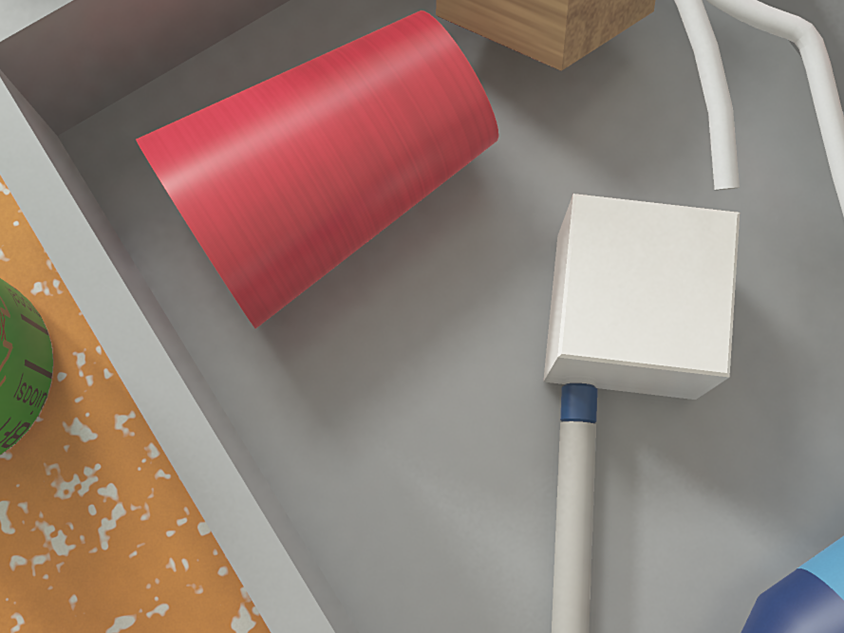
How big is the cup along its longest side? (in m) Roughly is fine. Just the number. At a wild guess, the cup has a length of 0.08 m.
0.1
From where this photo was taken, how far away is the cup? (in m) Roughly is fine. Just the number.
0.36
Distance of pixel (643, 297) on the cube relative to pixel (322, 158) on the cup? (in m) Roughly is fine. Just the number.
0.1
